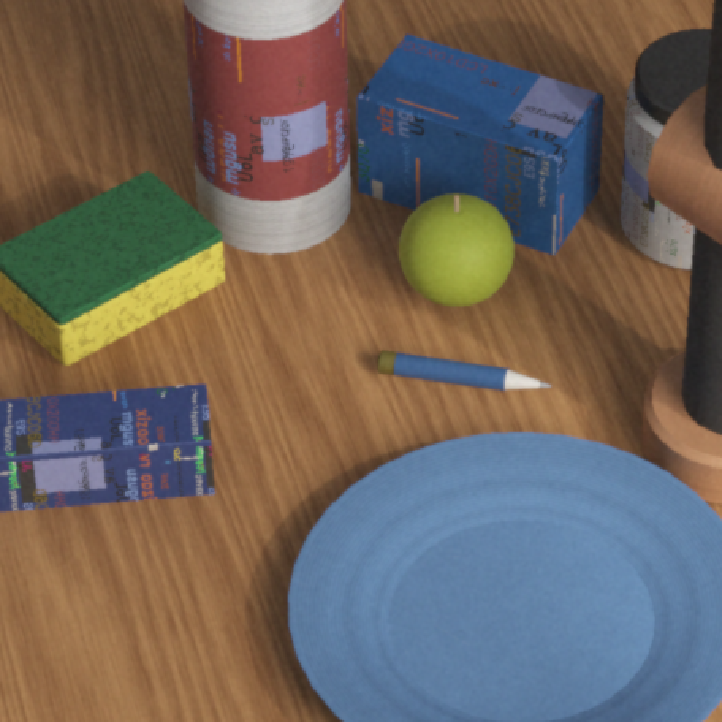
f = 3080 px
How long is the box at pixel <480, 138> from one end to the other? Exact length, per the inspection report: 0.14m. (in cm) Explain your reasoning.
Real size ≈ 14.0 cm (from the question)
There's nothing to calculate: the length is 14.0 cm.
